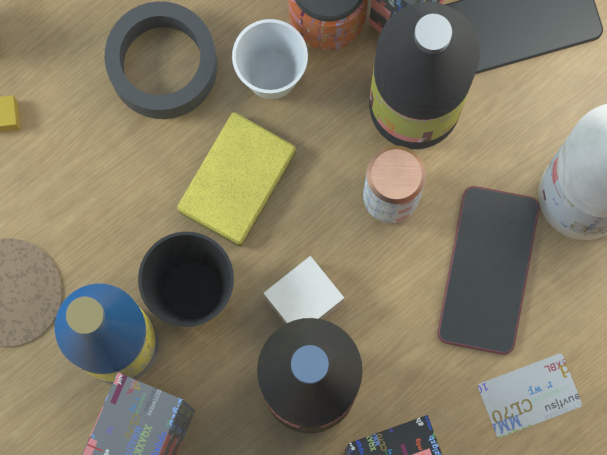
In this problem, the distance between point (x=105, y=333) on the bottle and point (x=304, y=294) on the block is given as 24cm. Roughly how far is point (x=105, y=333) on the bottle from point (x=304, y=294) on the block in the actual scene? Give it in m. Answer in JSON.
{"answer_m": 0.24}
